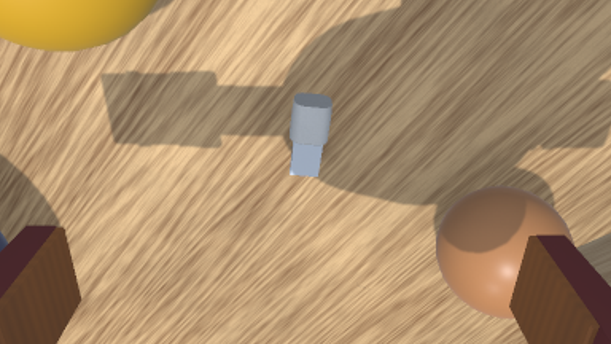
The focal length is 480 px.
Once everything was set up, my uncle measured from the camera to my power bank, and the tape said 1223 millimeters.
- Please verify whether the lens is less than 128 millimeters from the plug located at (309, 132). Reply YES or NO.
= NO
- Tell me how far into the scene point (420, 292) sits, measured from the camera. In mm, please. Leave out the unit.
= 266
